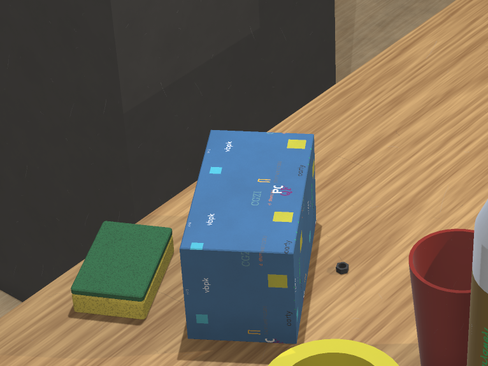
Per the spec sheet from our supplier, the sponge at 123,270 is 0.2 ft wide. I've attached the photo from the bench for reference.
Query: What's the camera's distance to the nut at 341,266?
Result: 4.2 ft.
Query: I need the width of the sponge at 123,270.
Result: 0.2 ft.
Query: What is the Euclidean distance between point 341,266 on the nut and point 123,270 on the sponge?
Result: 0.6 ft.
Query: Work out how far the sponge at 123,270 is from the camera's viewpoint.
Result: 4 ft.
